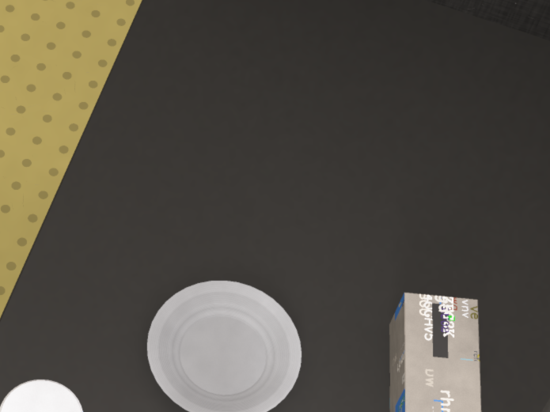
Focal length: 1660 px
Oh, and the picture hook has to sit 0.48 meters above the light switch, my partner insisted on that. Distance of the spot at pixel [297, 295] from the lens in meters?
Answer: It's 1.63 meters away.
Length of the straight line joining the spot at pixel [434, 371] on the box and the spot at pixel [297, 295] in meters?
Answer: Roughly 0.17 meters in a straight line.
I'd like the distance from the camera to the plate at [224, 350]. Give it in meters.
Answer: I'd estimate 1.59 meters.
